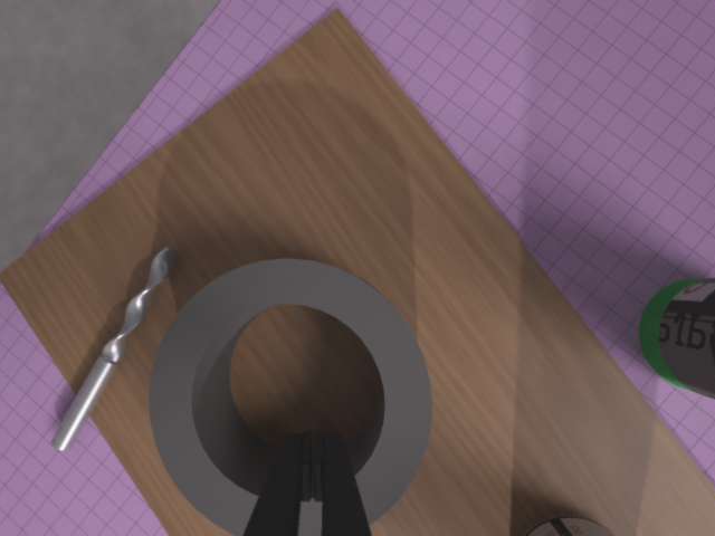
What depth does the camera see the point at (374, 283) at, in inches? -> 9 inches
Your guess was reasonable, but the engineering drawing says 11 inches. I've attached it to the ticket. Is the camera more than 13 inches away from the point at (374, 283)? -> No
